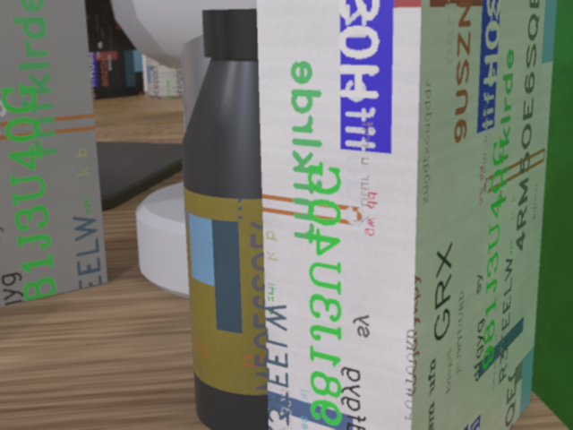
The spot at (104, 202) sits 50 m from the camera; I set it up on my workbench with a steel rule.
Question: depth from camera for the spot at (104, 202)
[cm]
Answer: About 50.2 centimeters, going by the photo. Is 50 m a typo?

